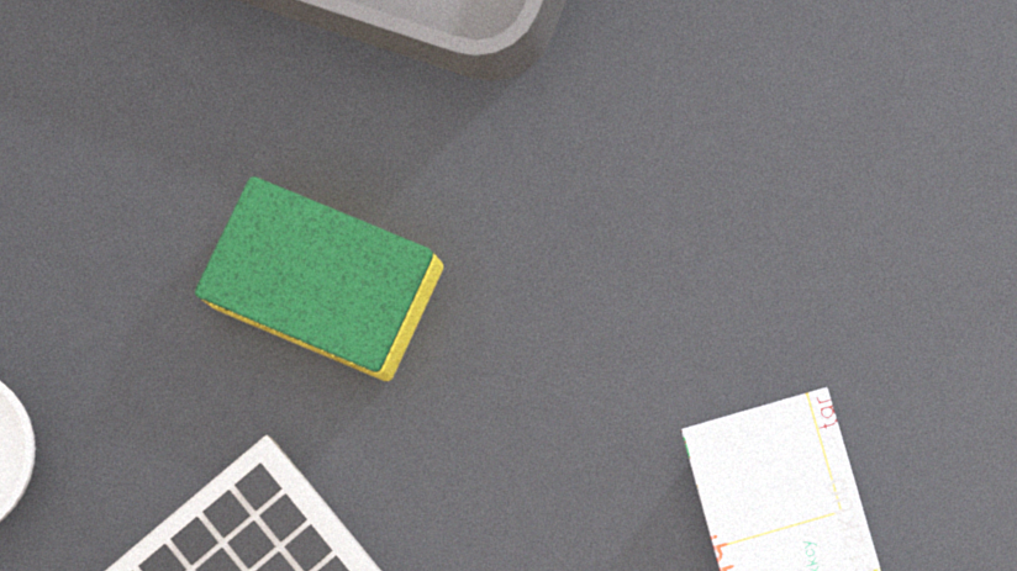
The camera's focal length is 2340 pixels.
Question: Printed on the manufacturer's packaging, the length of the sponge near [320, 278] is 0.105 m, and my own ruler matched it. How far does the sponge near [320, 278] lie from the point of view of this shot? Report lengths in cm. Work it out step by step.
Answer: Physical size = 10.5 cm (given)
Endpoints: (221, 236), (418, 319)
Size in pixels = sqrt((418 - 221)**2 + (319 - 236)**2) = 214 px
Distance = focal length * physical size / size in pixels = 2340 * 10.5 / 214 = 114.8 cm
